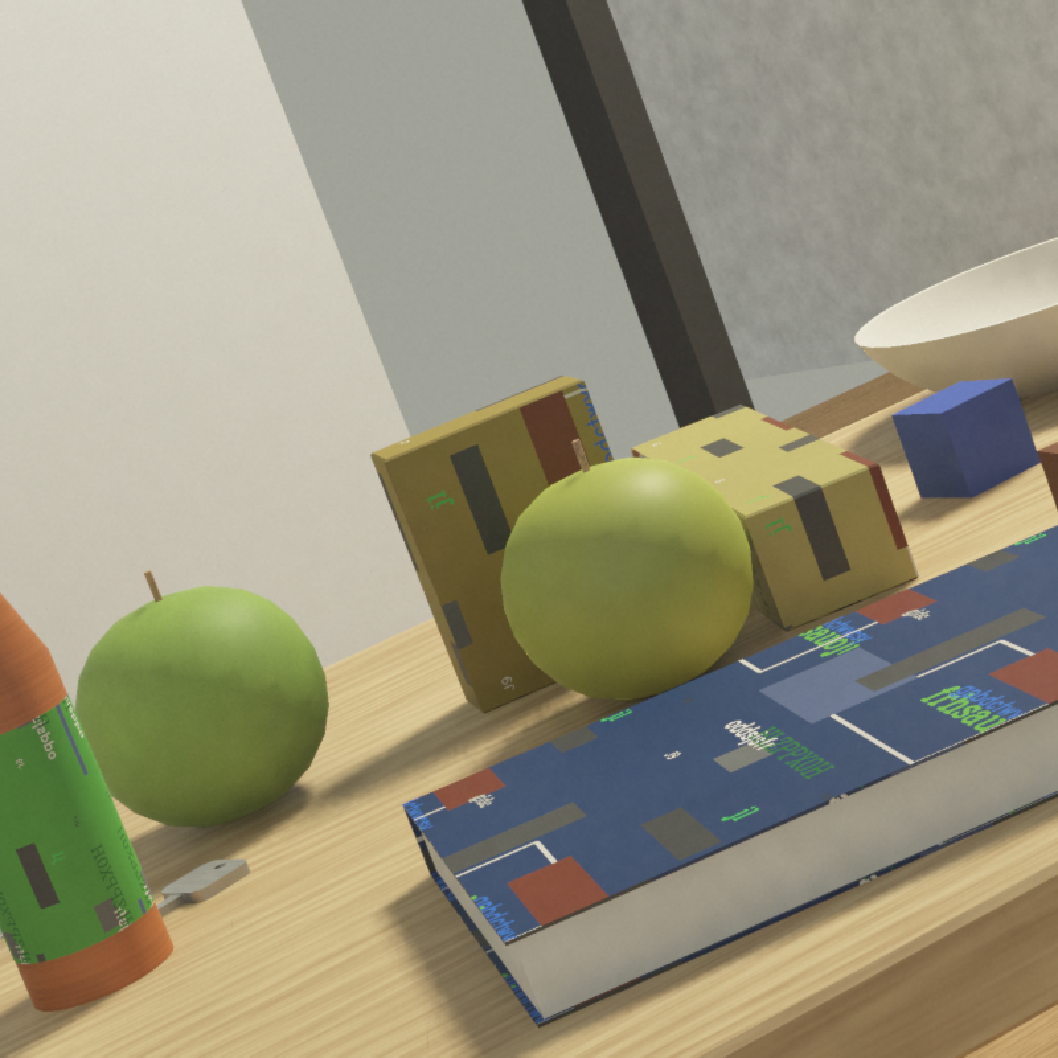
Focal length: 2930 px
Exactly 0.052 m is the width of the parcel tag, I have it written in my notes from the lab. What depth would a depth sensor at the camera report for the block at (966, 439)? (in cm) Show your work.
Actual size ≈ 4.4 cm
Endpoints: (907, 460), (1025, 418)
Size in the image = √((1025 − 907)² + (460 − 418)²) = 125 px
Distance = focal length × actual size ÷ size in the image = 2930 × 4.4 ÷ 125 = 103.1 cm
